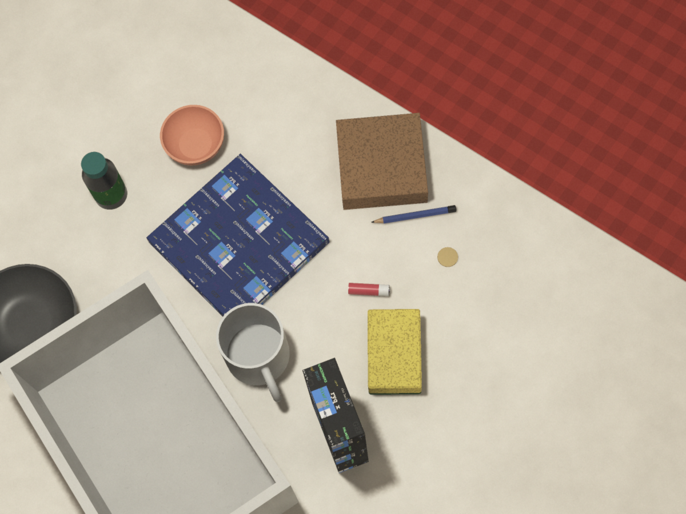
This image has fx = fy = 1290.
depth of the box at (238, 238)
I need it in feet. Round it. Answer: 5 feet
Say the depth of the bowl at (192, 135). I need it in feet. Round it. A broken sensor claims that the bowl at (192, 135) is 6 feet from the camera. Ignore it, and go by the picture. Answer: 5 feet
